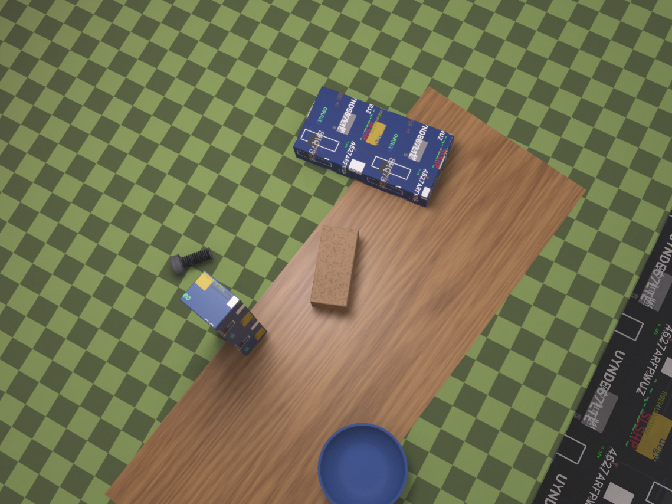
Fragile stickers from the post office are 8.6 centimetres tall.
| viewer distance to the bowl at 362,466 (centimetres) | 100.9 |
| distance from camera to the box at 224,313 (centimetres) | 87.6 |
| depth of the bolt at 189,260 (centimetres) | 107.5 |
